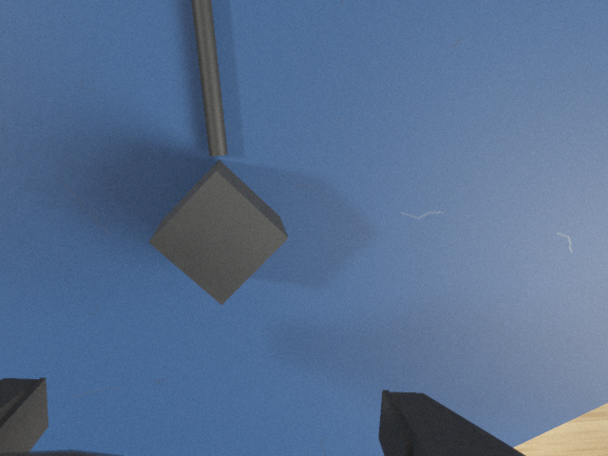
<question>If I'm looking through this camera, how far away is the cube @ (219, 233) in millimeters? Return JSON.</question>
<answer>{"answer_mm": 119}</answer>
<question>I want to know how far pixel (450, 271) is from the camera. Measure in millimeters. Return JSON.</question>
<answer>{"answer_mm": 155}</answer>
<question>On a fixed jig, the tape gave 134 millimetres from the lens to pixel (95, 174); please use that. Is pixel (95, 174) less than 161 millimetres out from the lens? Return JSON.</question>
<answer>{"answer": true}</answer>
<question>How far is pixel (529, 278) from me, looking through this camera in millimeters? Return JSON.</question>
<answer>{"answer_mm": 159}</answer>
